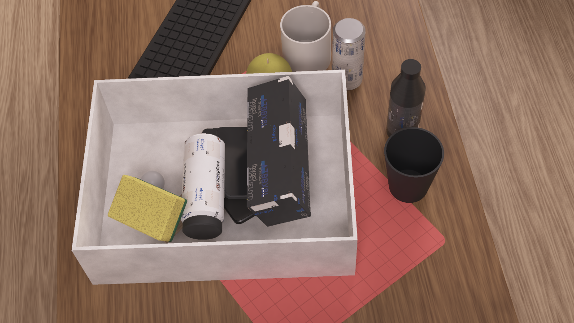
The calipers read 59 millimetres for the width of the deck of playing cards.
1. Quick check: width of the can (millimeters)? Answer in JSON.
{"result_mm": 52}
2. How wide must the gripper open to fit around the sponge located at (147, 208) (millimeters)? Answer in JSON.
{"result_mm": 69}
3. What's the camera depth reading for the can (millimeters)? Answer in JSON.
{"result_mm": 1312}
